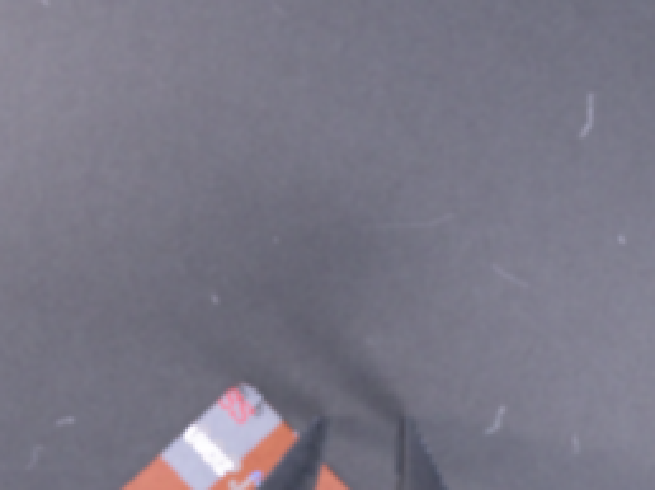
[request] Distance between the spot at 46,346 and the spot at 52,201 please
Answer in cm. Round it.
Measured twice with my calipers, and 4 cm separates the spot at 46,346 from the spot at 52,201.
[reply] 4 cm.
